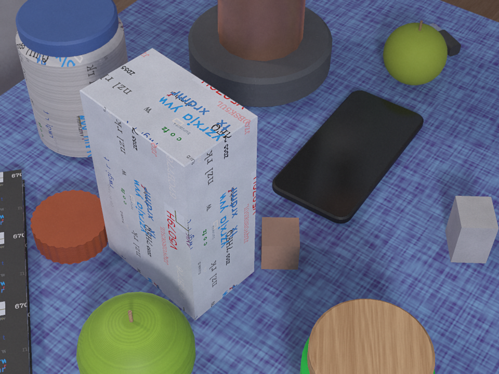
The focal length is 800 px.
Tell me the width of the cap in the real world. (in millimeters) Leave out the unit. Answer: 55
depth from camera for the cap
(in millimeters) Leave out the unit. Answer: 629
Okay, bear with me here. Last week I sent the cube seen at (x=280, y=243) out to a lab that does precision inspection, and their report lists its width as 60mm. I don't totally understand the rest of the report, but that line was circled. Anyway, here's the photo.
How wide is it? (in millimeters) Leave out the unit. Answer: 60
